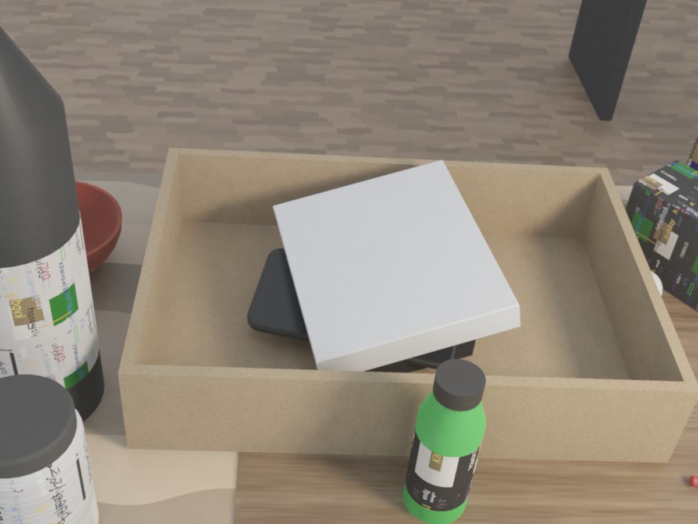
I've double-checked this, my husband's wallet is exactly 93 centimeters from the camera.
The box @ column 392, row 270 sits 67.7 centimeters from the camera.
